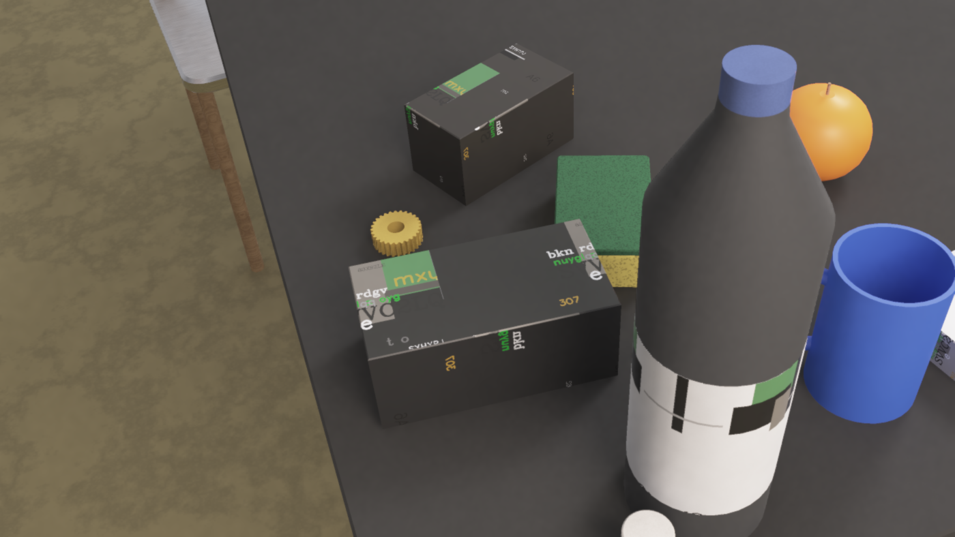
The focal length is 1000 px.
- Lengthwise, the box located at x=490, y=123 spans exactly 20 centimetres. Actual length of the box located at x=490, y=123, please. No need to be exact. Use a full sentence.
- The overall length of the box located at x=490, y=123 works out to 20 centimetres.
